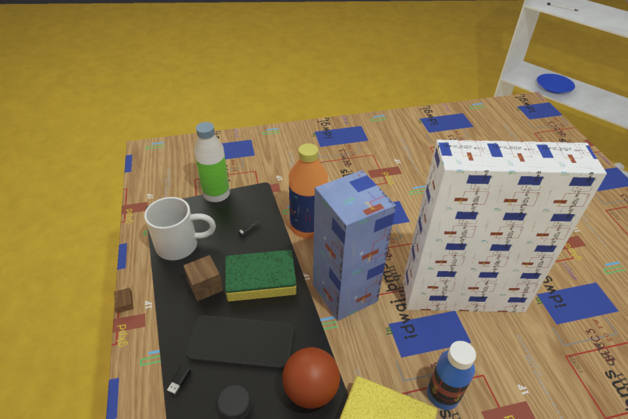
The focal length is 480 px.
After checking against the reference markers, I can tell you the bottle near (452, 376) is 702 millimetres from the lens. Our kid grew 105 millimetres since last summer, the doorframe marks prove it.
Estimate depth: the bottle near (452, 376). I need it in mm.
702
